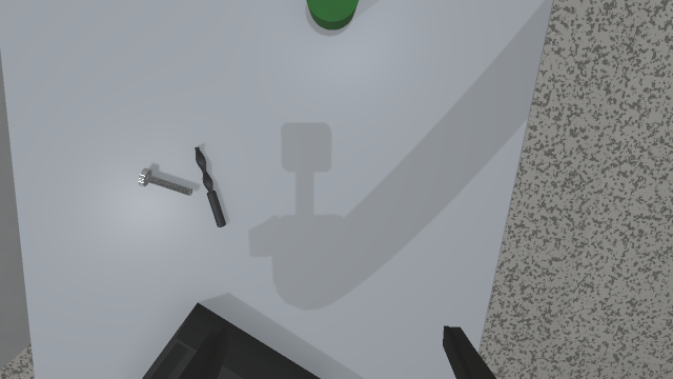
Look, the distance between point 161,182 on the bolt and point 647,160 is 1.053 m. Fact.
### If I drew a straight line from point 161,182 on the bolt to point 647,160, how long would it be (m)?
1.053 m

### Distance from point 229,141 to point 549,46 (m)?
Roughly 0.809 m

